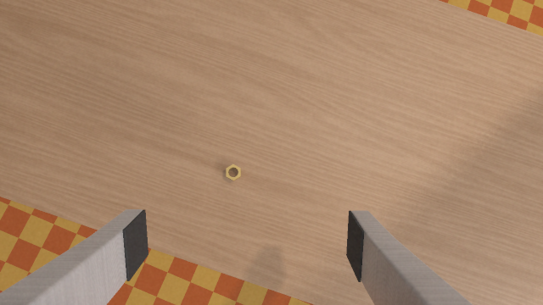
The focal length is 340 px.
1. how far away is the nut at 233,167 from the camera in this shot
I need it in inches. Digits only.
8.9
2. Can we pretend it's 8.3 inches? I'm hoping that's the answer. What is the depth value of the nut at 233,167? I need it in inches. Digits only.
8.9
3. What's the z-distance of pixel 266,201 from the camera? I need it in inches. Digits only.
9
